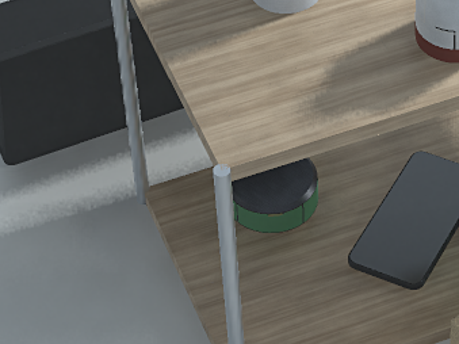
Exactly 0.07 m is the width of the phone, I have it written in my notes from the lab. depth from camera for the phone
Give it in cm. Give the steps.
True span ≈ 7.0 cm (as stated)
Opposite edges: (381, 201), (449, 241)
Span in the image = √((449 − 381)² + (241 − 201)²) = 79 px
Focal length ≈ 2030 px
Distance from the camera = focal length × true span / span in the image = 2030 × 7.0 / 79 = 179.9 cm
